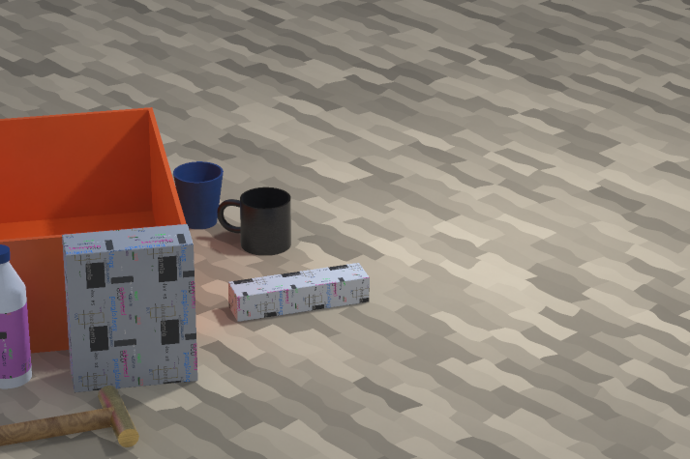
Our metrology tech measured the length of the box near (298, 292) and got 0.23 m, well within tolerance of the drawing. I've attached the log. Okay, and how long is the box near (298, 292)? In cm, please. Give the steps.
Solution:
True size ≈ 23.0 cm (as stated)
So the length is 23.0 cm.
